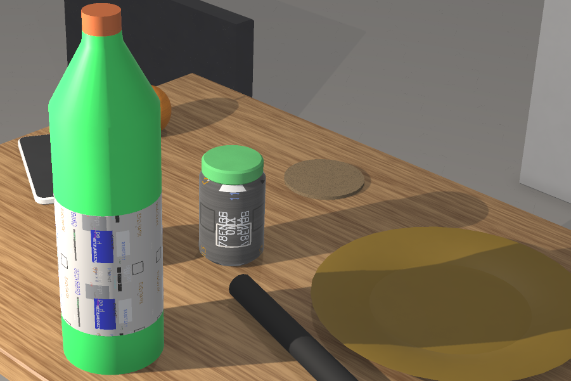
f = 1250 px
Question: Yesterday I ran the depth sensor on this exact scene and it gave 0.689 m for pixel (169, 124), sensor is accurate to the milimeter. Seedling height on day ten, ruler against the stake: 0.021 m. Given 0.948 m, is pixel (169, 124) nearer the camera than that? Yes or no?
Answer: Yes

